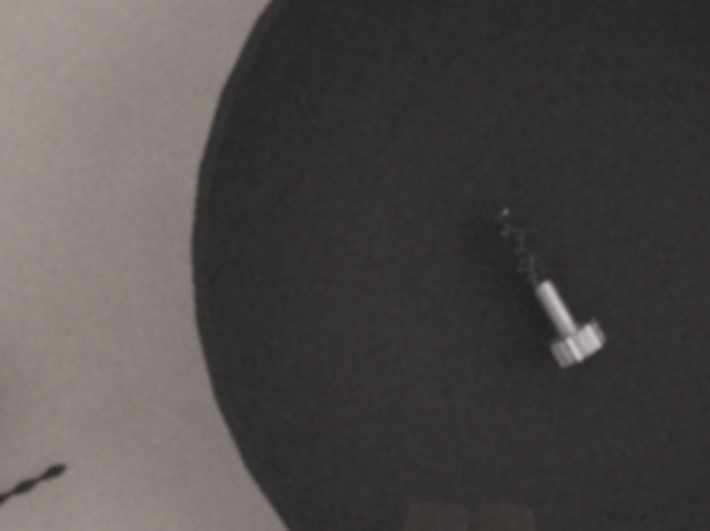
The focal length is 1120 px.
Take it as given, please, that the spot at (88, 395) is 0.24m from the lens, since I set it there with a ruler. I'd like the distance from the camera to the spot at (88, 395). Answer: 0.24m
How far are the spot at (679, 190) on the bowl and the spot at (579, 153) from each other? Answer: Around 0.022m
